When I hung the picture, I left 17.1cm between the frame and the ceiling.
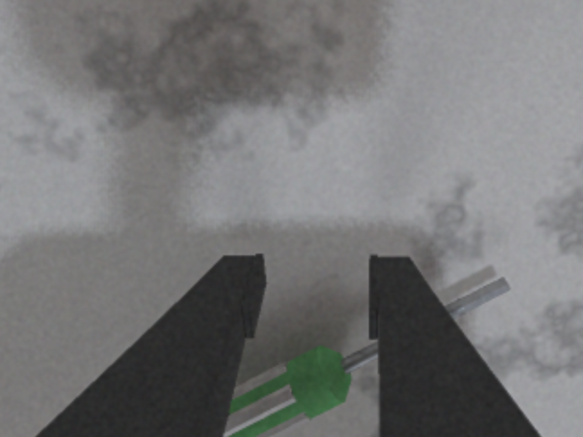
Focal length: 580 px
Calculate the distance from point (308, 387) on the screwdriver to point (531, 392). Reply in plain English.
Straight-line distance, point (308, 387) on the screwdriver to point (531, 392): 5.5cm.
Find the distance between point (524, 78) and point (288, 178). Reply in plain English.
A straight line from point (524, 78) to point (288, 178) would be 4.9cm long.
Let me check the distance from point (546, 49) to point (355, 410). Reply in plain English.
The segment joining point (546, 49) and point (355, 410) has a length of 8.9cm.
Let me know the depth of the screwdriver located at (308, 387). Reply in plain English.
The z-distance from the camera to the screwdriver located at (308, 387) is 11.9cm.
